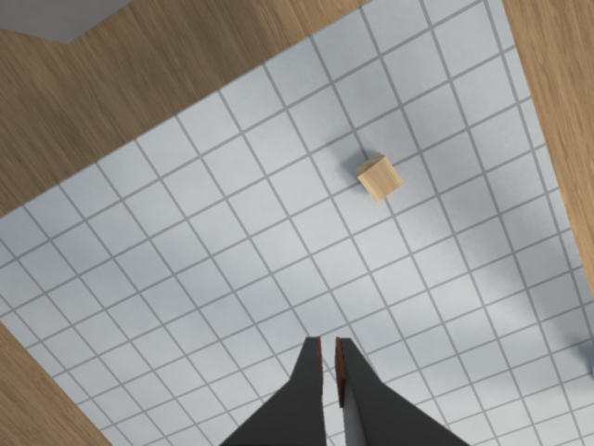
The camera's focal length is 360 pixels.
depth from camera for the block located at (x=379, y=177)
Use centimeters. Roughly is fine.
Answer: I'd estimate 35 cm.
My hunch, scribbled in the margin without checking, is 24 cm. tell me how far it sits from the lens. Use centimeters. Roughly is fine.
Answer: Its depth is about 35 cm.
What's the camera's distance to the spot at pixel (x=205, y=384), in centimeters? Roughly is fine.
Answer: Looks like 48 cm.
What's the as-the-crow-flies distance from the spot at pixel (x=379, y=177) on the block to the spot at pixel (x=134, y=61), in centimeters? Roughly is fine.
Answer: 85 cm
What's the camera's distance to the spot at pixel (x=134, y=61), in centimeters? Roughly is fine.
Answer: About 93 cm.
